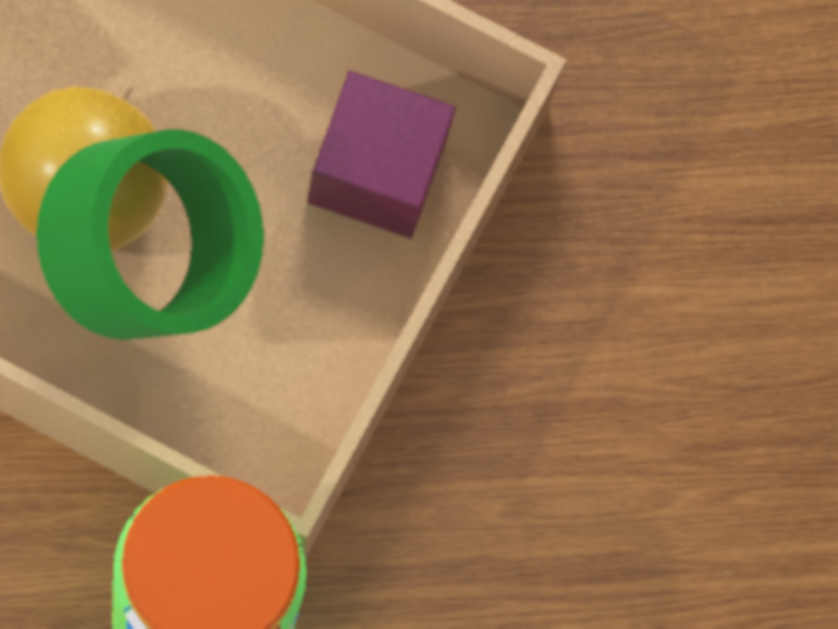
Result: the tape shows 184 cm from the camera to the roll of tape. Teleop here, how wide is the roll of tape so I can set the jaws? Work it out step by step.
Depth ≈ 184.0 cm (as stated)
Edge pixels: (38, 257), (261, 215)
Span in the image = √((261 - 38)² + (257 - 215)²) = 227 px
Focal length ≈ 4030 px
Actual span = depth × span in the image / focal length = 184.0 × 227 / 4030 = 10.4 cm
